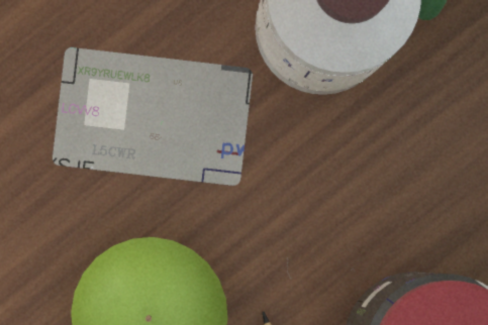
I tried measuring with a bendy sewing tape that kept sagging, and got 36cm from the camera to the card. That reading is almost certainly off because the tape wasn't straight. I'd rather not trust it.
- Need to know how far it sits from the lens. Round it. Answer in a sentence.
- The camera is separated from the card by 72cm.
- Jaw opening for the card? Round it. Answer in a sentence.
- The true width of the card is 5cm.
